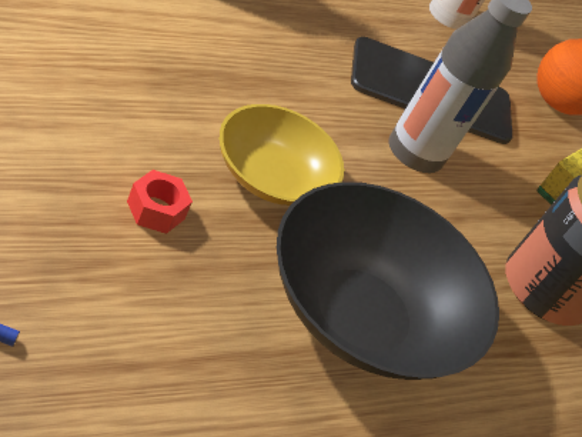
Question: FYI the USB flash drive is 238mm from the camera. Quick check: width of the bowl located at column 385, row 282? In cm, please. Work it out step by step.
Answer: Depth ≈ 70.0 cm
Endpoints: (299, 196), (469, 366)
Apparent size = √((469 − 299)² + (366 − 196)²) = 240 px
Focal length ≈ 1000 px
True size = depth × apparent size ÷ focal length = 70.0 × 240 ÷ 1000 = 16.8 cm
